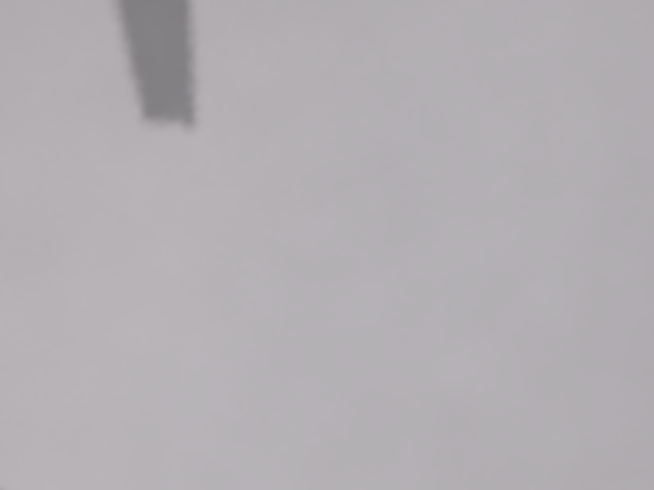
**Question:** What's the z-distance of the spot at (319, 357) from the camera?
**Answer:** Approx. 0.185 m.

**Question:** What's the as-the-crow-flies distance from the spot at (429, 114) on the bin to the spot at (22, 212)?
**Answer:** Approx. 0.068 m.

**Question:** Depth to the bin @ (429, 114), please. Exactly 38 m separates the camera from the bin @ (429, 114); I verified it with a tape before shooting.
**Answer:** I think there's been a mix-up: it looks like 0.172 m, not 38 m.

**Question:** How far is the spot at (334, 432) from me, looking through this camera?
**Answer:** Approx. 0.188 m.

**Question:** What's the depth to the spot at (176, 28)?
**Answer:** Approx. 0.172 m.

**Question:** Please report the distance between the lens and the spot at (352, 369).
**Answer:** Approx. 0.185 m.

